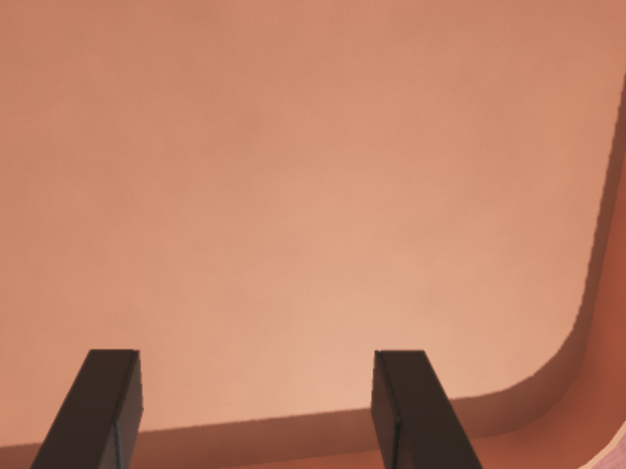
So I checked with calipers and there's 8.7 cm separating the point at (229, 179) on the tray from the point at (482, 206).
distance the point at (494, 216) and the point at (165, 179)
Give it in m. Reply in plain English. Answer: The segment joining the point at (494, 216) and the point at (165, 179) has a length of 0.112 m.
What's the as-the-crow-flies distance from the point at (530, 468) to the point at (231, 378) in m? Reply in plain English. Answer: Taking depth into account, the point at (530, 468) and the point at (231, 378) are 0.114 m apart.
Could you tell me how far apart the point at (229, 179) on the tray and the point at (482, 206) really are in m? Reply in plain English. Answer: A straight line from the point at (229, 179) on the tray to the point at (482, 206) would be 0.087 m long.
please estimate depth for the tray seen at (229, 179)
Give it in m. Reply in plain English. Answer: The depth of the tray seen at (229, 179) is 0.227 m.
